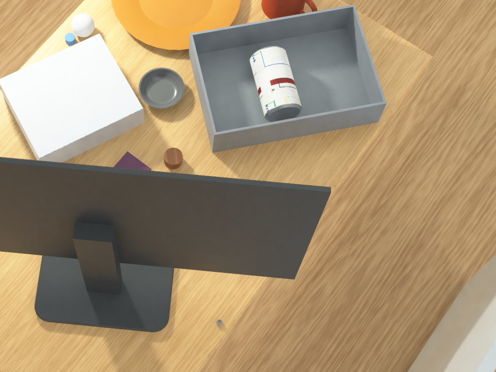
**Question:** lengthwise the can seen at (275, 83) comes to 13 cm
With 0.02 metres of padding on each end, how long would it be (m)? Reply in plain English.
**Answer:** That would be 0.17 metres.

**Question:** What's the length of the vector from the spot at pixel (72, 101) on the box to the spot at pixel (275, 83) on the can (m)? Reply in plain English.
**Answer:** Between the spot at pixel (72, 101) on the box and the spot at pixel (275, 83) on the can, the distance is 0.35 metres.

